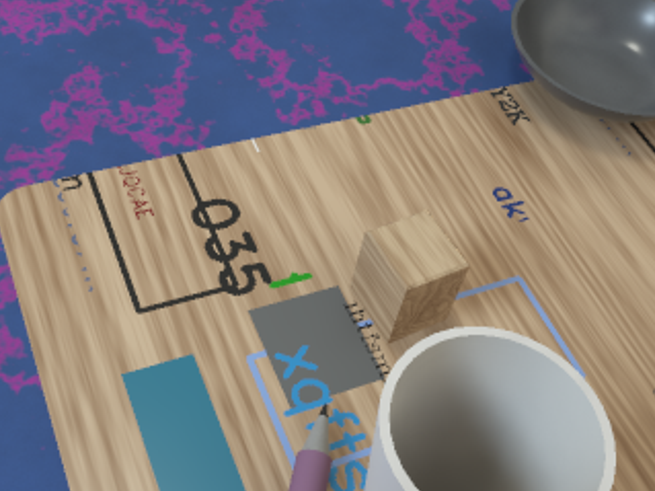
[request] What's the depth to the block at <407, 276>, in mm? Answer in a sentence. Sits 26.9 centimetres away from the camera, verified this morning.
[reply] That's 269 mm.
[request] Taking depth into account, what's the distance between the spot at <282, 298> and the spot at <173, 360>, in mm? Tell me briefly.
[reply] Straight line: 41 mm.
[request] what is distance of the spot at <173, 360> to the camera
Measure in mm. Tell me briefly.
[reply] 277 mm from the camera.
